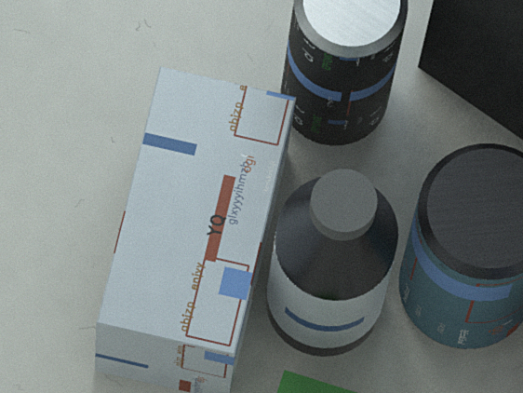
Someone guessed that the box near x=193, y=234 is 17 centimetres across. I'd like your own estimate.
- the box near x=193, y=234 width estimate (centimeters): 7
